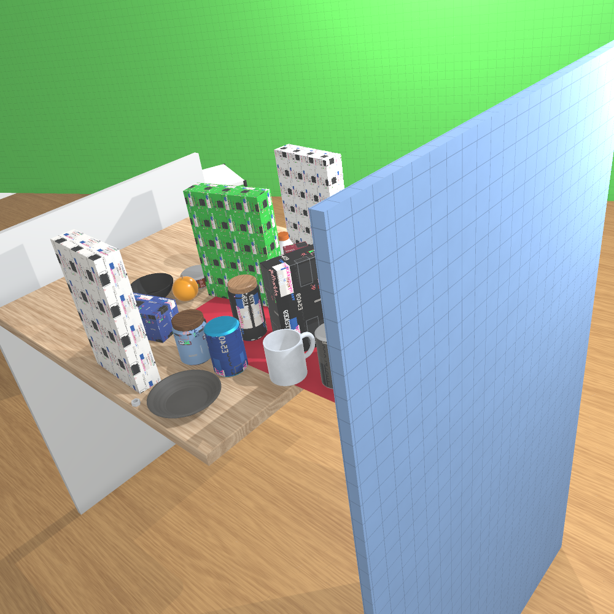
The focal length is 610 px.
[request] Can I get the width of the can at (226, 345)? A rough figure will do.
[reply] About 7 cm
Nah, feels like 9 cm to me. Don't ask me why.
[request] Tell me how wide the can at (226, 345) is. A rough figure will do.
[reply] About 7 cm
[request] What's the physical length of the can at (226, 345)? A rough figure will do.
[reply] About 13 cm
